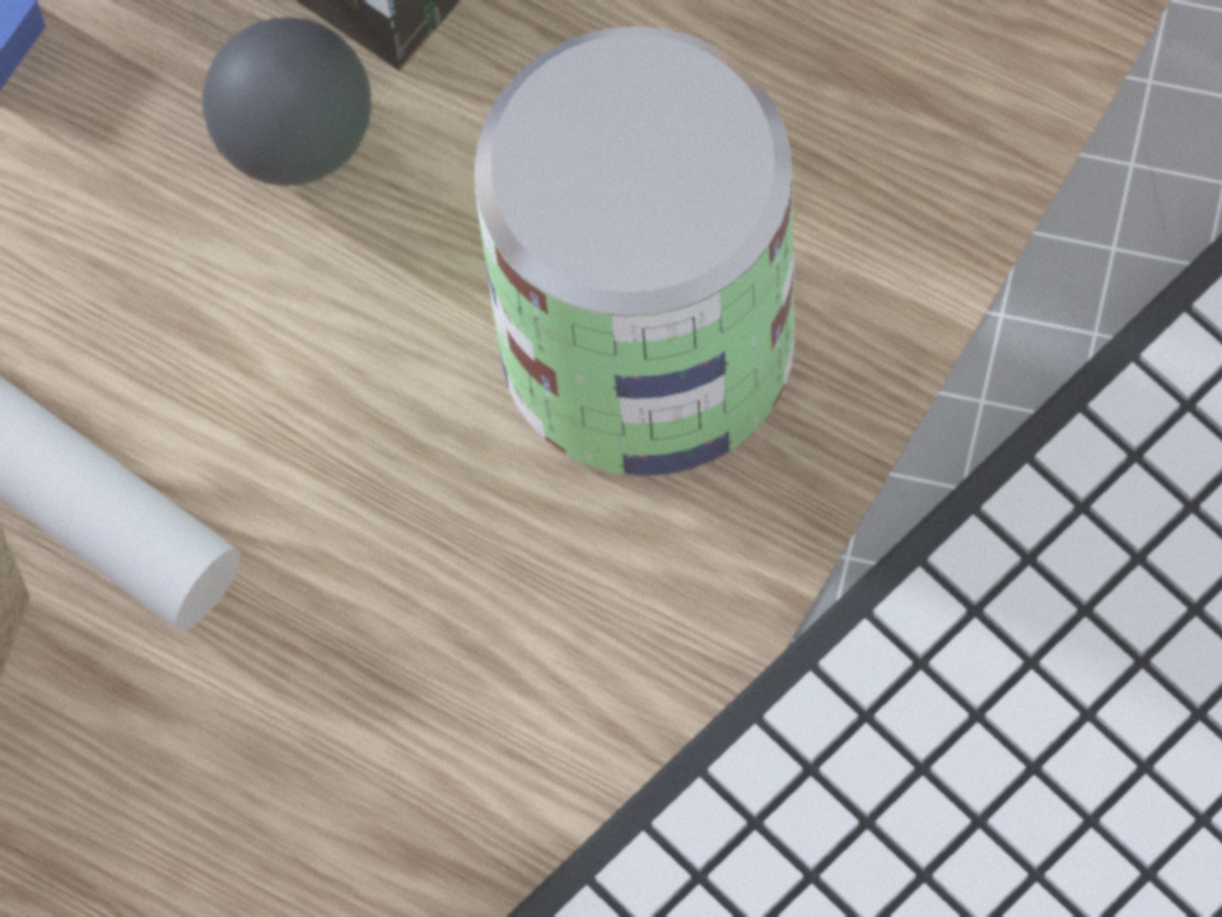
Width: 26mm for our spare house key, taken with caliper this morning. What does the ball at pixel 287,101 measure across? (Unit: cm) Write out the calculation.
Distance: about 127.0 cm
Opposite edges: (203, 101), (371, 101)
Apparent size = 371 - 203 = 168 px
Focal length: about 5060 px
True size = distance * apparent size / focal length = 127.0 * 168 / 5060 = 4.2 cm
